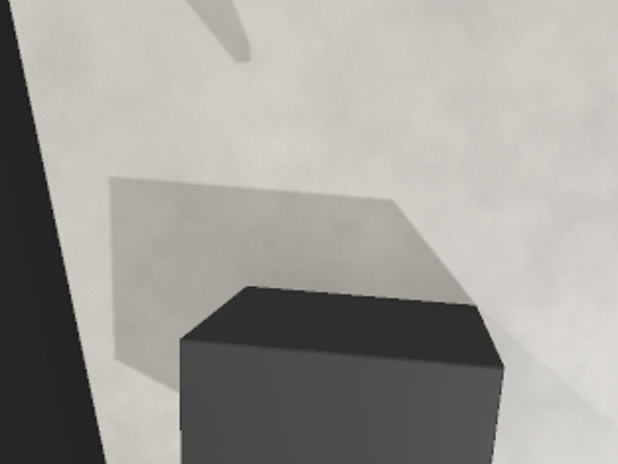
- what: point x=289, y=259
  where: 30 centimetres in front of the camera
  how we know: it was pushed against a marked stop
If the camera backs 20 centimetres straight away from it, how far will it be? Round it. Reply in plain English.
That comes to 50 centimetres.
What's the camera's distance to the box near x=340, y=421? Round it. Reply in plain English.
The camera is separated from the box near x=340, y=421 by 21 centimetres.
